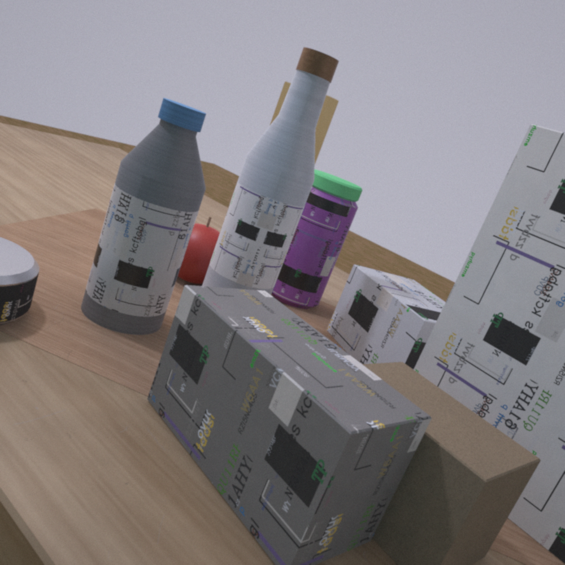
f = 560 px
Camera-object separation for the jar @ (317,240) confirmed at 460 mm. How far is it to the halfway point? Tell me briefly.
That comes to 230 mm.
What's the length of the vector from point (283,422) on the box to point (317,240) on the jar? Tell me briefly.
Straight line: 274 mm.
